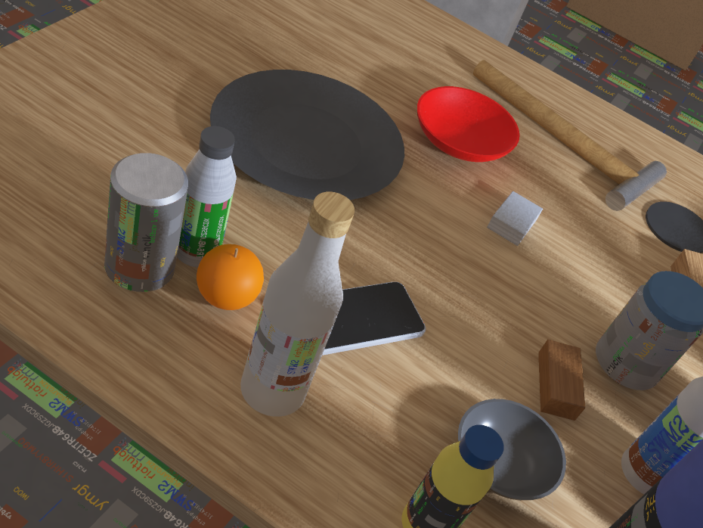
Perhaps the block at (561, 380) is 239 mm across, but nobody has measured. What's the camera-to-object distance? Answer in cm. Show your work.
Actual size ~ 4.1 cm
Opposite edges: (540, 380), (582, 378)
Apparent size = sqrt((582 - 540)**2 + (380 - 378)**2) = 42 px
Focal length ~ 870 px
Depth = focal length * actual size / apparent size = 870 * 4.1 / 42 = 84.9 cm
